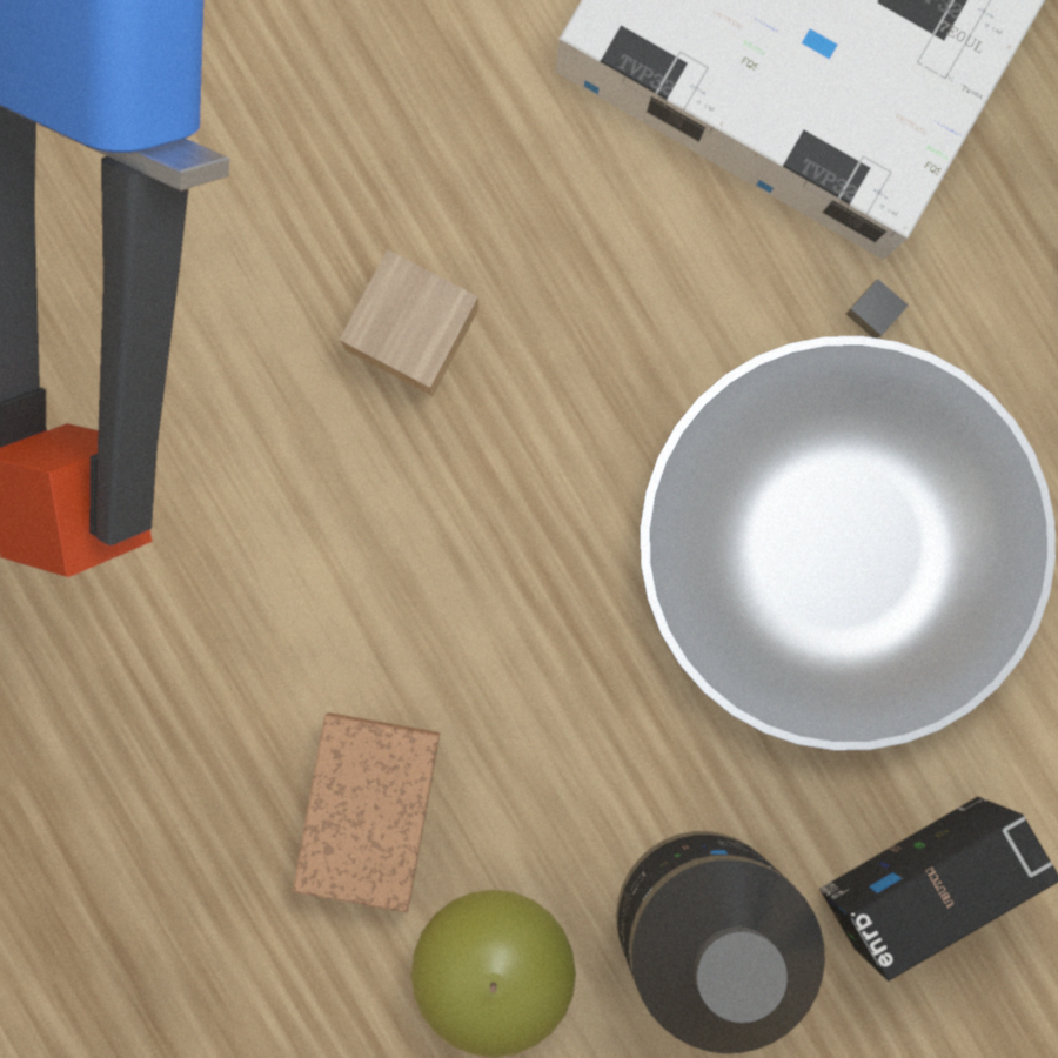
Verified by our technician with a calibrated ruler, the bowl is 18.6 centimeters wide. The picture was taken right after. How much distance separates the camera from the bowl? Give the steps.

Real span = 18.6 cm (your figure)
Edge pixels: (671, 649), (1024, 437)
Apparent span = √((1024 − 671)² + (649 − 437)²) = 412 px
Focal length ≈ 2380 px
Depth = focal length × real span / apparent span = 2380 × 18.6 / 412 = 107.4 cm
